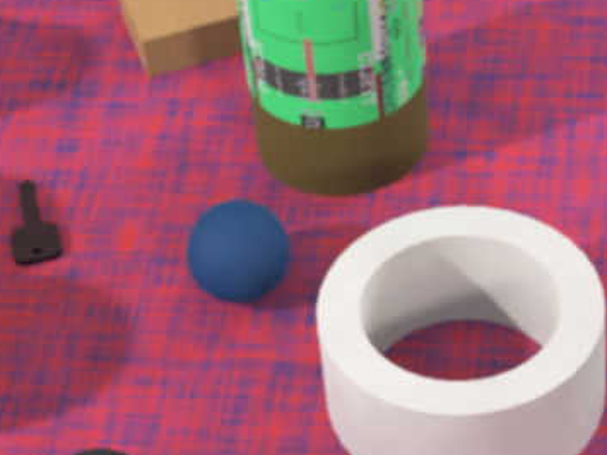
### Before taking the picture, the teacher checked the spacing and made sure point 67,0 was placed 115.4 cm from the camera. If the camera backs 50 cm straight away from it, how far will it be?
It works out to 165.4 cm.

